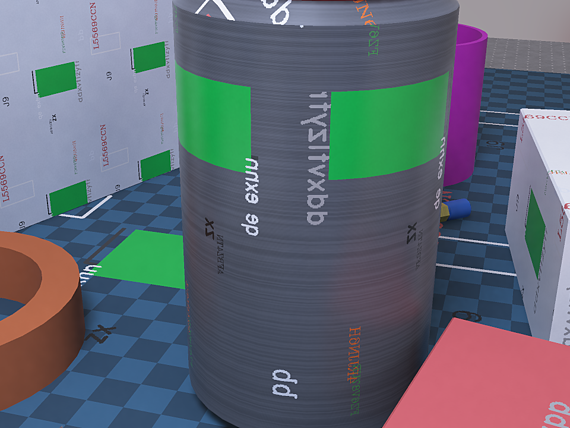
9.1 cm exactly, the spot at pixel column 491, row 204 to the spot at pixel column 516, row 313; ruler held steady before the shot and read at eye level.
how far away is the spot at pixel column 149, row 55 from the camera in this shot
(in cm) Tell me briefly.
34.9 centimeters.
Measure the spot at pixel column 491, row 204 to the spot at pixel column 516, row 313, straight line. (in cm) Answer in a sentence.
No need to estimate: it's 9.1 centimeters.
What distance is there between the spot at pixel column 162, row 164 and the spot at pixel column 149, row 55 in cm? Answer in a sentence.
It comes to 5 centimeters.
